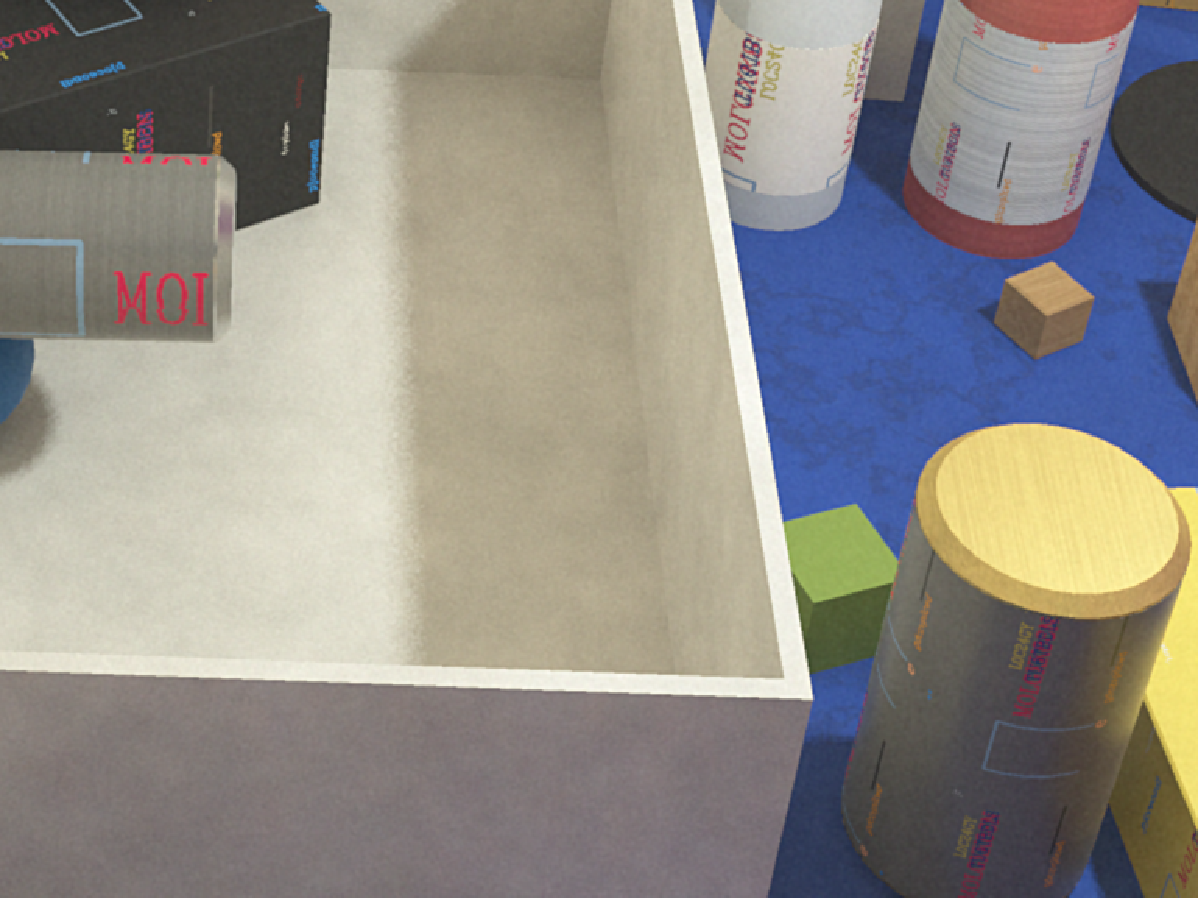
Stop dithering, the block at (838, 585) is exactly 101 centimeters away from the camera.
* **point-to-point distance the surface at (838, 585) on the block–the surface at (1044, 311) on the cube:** 20 centimeters
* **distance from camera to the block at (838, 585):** 101 centimeters
